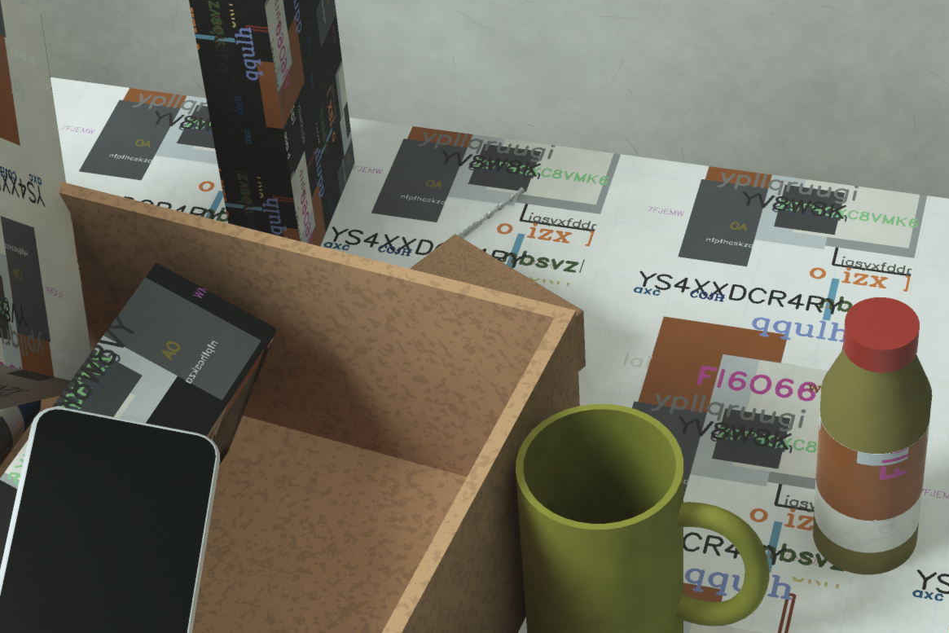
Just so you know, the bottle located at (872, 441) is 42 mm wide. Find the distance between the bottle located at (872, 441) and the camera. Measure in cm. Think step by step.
Real span = 4.2 cm (from the question)
Opposite edges: (818, 431), (927, 439)
Apparent span = sqrt((927 - 818)^2 + (439 - 431)^2) = 109 px
Focal length: about 2460 px
Distance = focal length * real span / apparent span = 2460 * 4.2 / 109 = 94.8 cm
